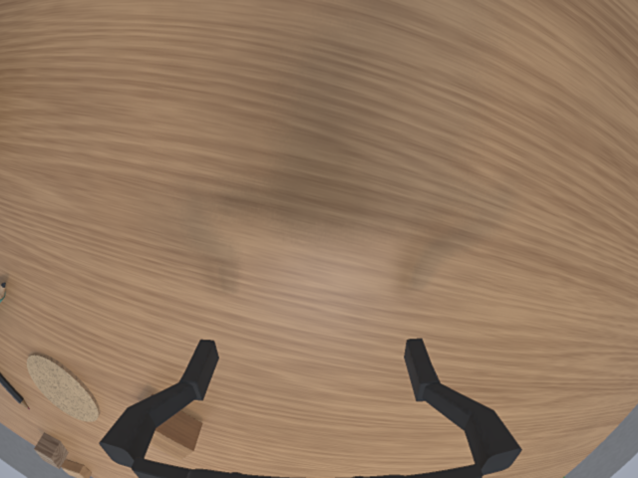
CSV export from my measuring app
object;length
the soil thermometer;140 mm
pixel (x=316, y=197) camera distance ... 153 mm
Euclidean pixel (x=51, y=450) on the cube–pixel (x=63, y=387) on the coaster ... 183 mm
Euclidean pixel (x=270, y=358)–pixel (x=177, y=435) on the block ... 108 mm
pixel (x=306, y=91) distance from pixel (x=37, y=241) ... 201 mm
